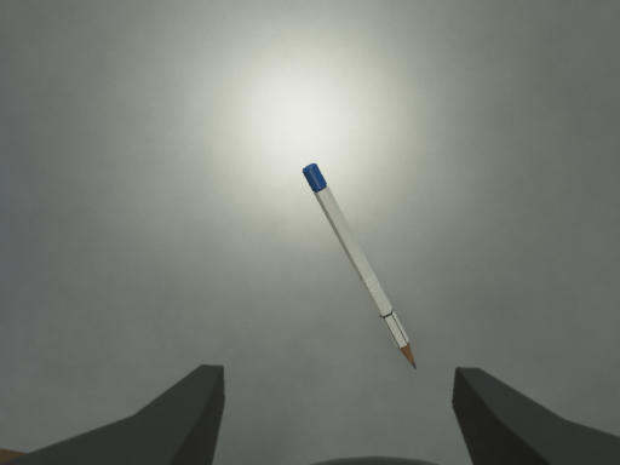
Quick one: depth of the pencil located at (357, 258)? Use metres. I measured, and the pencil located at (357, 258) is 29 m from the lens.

That 29 m doesn't fit this picture. I'd estimate 0.236 m.

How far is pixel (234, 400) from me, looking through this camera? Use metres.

The camera is 0.265 m from pixel (234, 400).

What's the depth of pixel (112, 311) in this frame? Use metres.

Roughly 0.246 m from the viewpoint.

